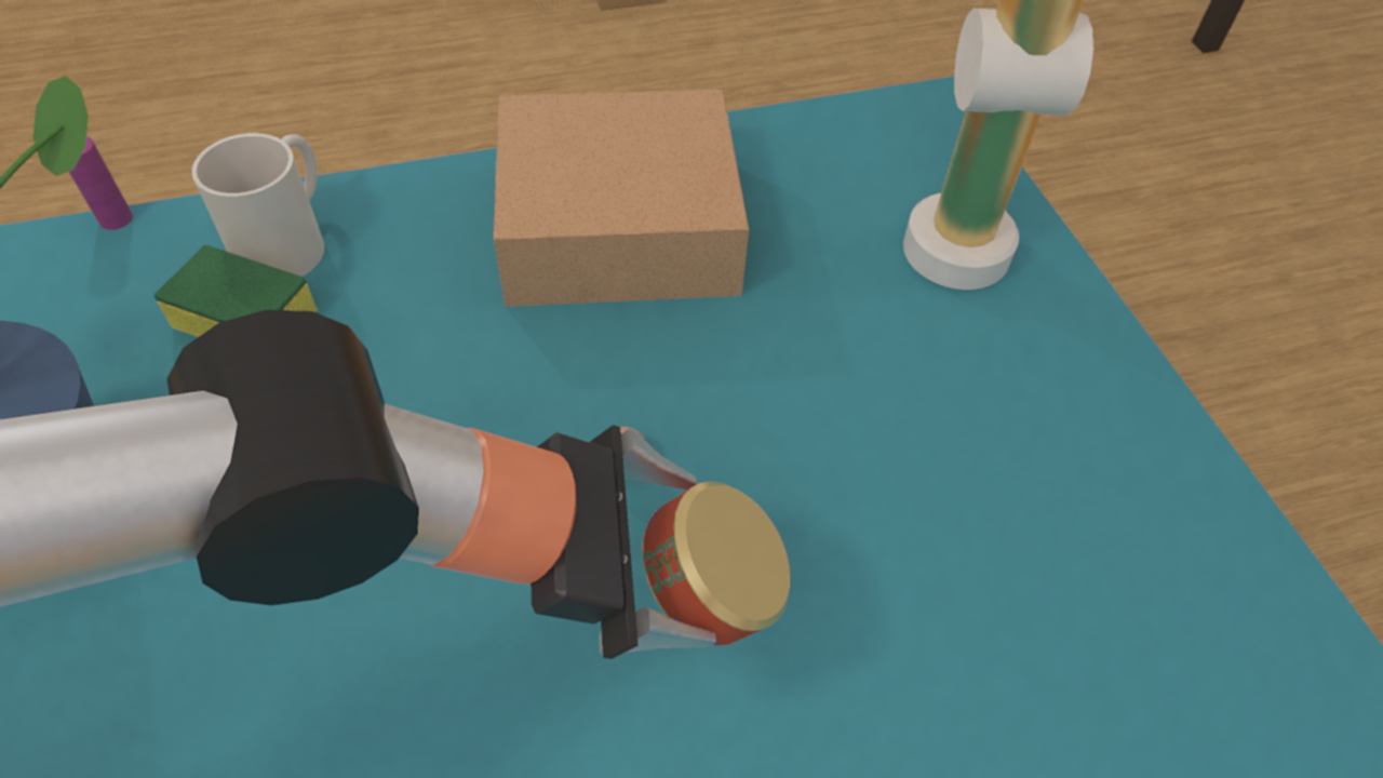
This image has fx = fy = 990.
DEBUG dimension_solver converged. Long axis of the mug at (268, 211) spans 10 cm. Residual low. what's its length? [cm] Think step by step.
True size = 10.0 cm, as given
So the length is 10.0 cm.
